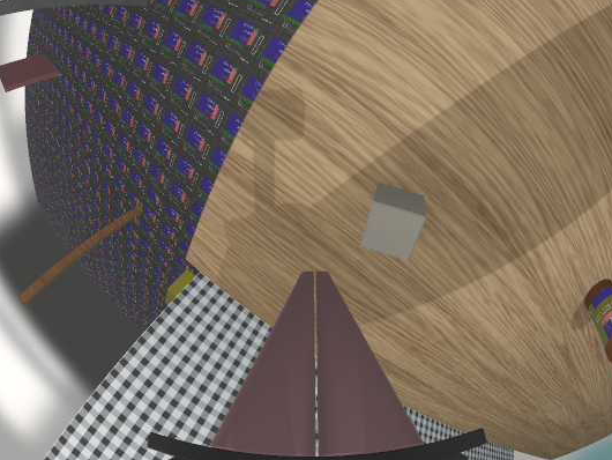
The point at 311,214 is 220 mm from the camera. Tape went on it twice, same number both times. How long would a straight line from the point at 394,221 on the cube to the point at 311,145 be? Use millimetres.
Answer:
Straight line: 83 mm.
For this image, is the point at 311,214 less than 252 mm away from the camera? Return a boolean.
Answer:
True
